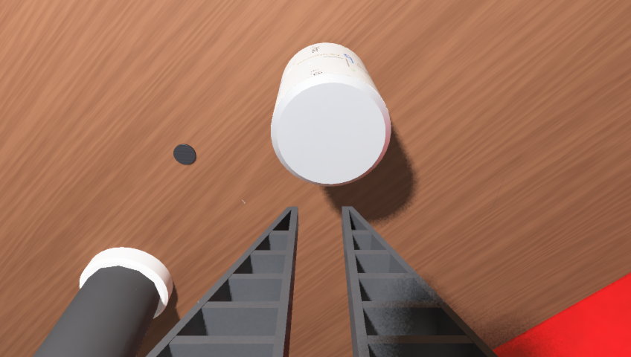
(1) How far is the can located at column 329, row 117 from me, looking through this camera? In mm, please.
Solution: About 243 millimetres.
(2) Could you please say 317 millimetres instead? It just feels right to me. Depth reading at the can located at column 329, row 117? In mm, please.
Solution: About 243 millimetres.
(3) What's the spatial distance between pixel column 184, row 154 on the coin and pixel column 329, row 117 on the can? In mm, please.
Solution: About 180 millimetres.
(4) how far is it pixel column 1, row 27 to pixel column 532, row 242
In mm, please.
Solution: About 515 millimetres.
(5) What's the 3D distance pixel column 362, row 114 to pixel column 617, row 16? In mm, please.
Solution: About 242 millimetres.
